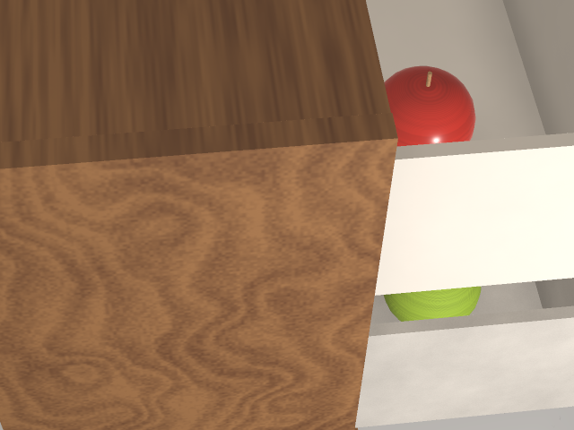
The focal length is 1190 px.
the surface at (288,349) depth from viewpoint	652mm
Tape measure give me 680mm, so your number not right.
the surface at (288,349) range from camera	680mm
